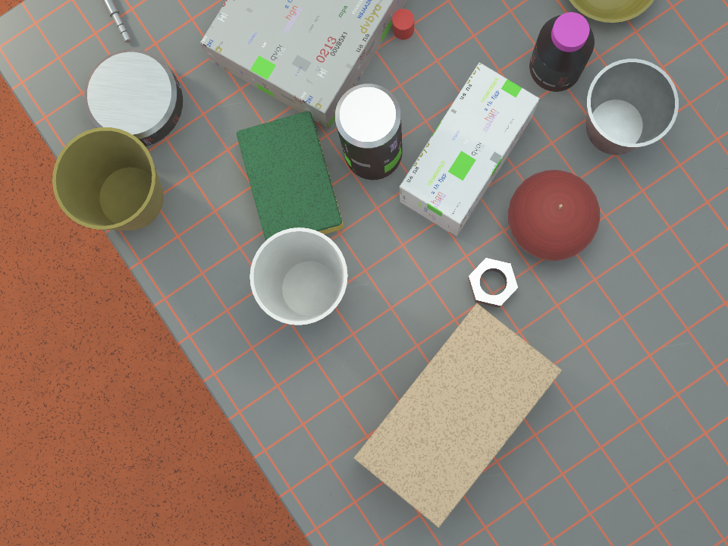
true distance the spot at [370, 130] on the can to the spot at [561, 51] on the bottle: 7 inches
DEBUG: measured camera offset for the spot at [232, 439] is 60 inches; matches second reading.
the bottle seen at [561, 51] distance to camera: 35 inches
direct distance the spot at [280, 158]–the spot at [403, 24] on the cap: 6 inches
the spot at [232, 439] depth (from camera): 60 inches
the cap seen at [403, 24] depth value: 37 inches
